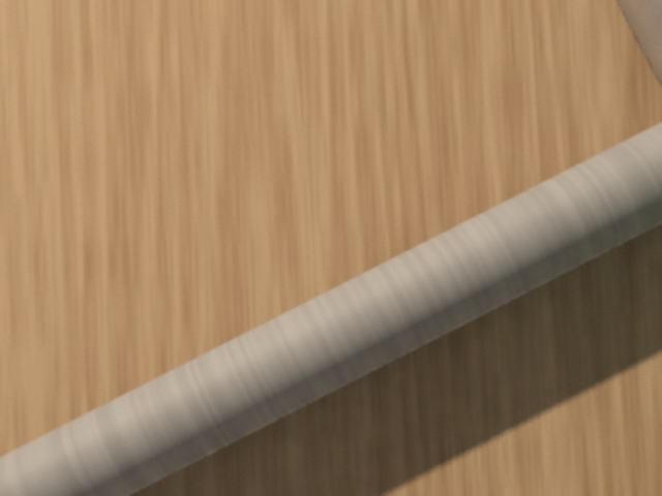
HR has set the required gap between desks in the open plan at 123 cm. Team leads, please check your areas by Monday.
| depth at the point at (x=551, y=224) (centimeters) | 32 |
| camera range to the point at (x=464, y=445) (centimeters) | 34 |
